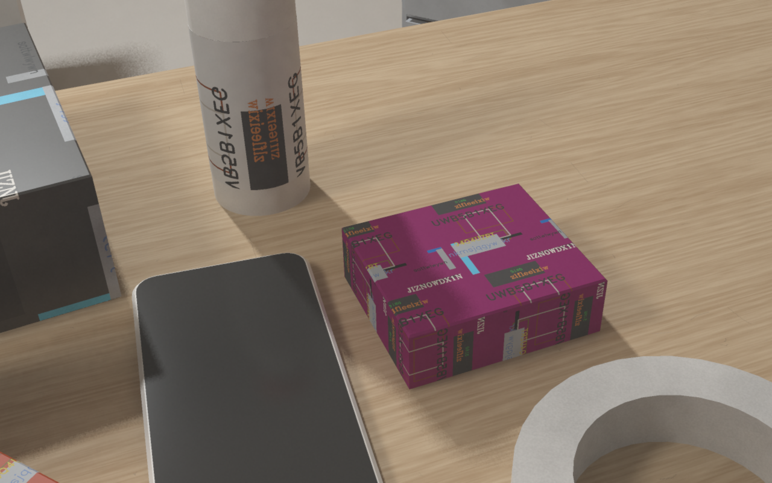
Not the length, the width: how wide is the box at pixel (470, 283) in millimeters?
90 millimetres

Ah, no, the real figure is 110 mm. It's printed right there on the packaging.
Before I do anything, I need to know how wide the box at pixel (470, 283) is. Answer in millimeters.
110 millimetres

